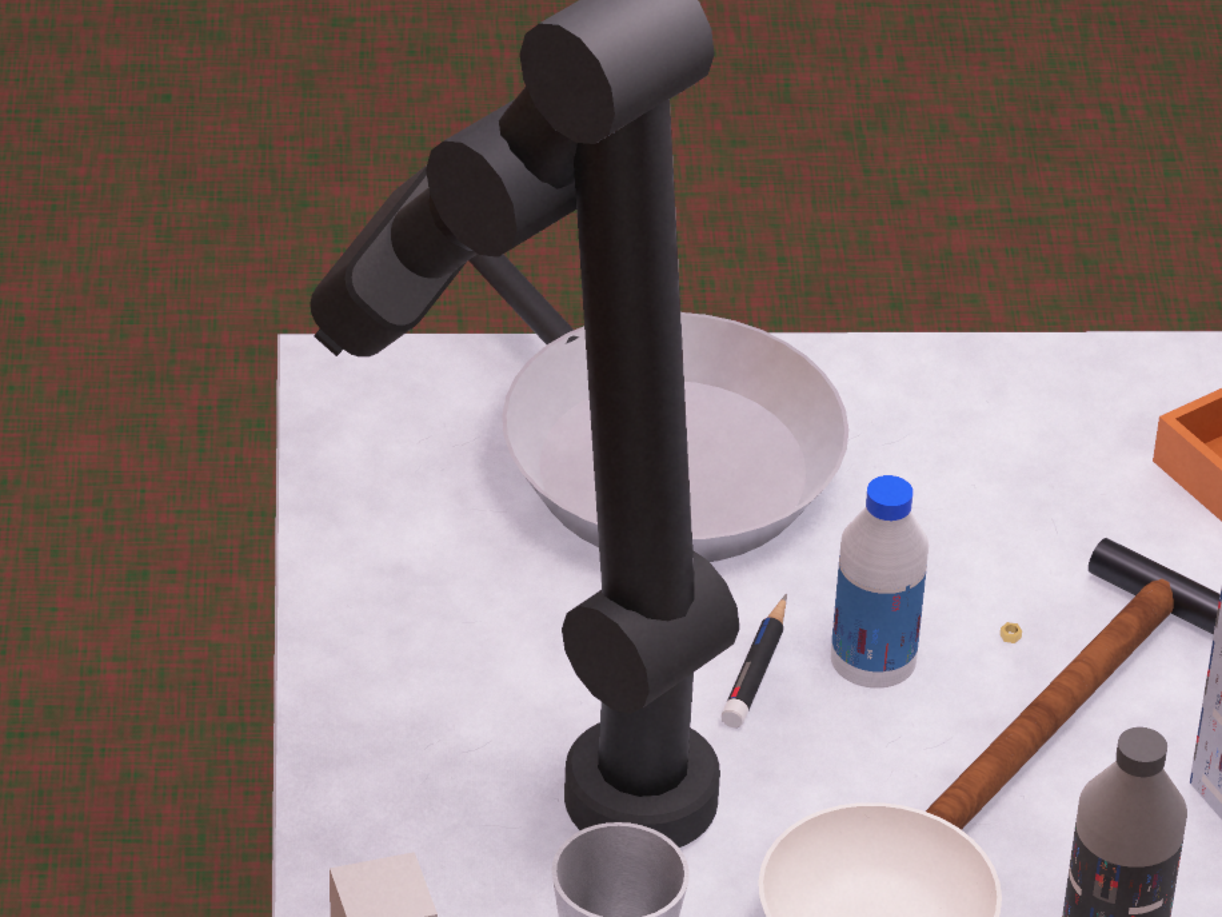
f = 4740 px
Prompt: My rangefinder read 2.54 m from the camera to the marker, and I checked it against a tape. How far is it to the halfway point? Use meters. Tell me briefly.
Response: It works out to 1.27 m.

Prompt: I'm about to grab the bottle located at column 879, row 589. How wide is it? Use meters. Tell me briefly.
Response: 0.05 m wide.

